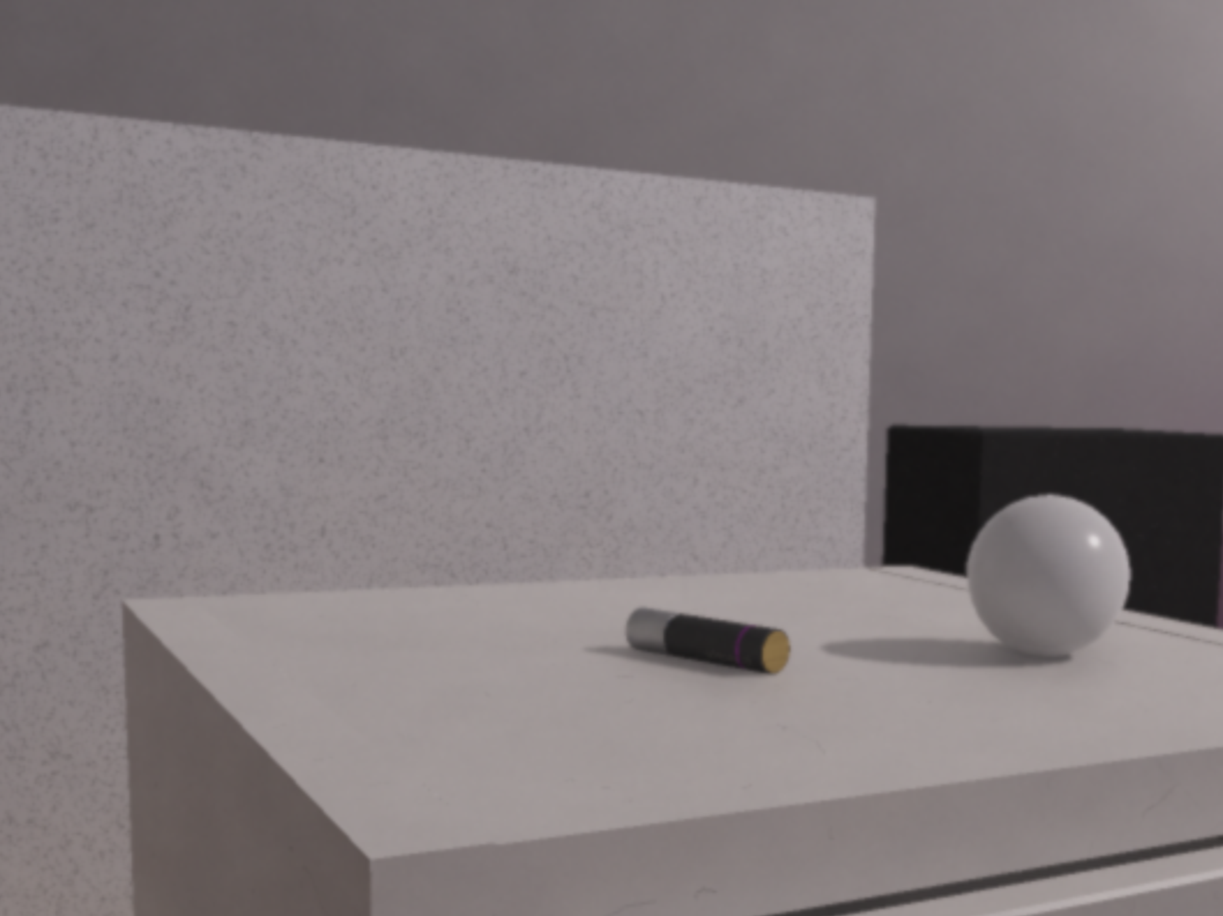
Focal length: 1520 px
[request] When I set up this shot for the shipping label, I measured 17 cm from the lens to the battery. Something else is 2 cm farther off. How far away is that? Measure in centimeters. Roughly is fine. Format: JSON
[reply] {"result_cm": 19}
